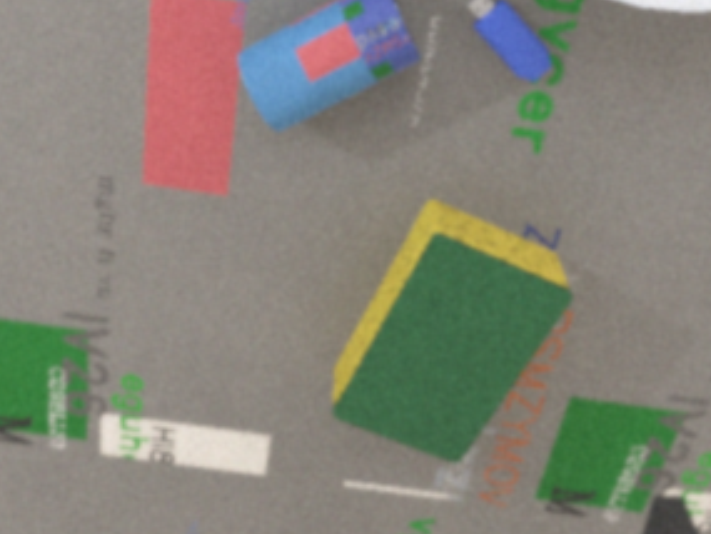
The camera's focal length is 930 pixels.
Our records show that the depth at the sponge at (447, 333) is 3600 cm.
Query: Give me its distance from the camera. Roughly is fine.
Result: It looks closer to 39 cm, so I'd double-check that 3600 cm.
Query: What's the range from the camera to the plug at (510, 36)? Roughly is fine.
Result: About 36 cm.
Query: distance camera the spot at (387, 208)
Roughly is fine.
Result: About 40 cm.
